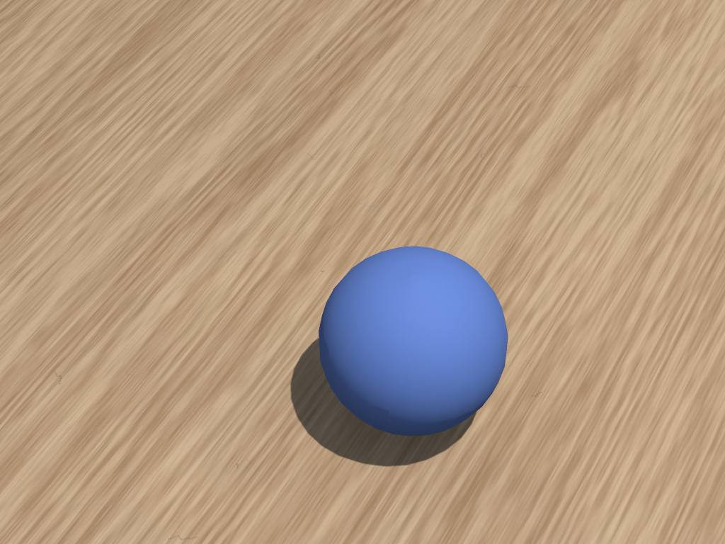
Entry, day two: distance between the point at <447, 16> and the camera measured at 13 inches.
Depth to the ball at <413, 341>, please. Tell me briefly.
The z-distance from the camera to the ball at <413, 341> is 8.8 inches.
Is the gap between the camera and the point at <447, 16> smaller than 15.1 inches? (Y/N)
Y
